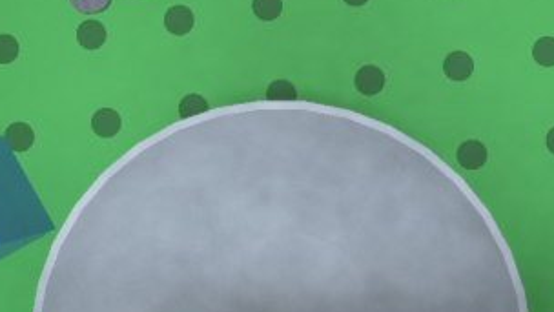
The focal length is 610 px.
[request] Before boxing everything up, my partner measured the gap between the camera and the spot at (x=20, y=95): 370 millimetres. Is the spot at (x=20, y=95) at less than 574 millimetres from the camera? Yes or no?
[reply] yes
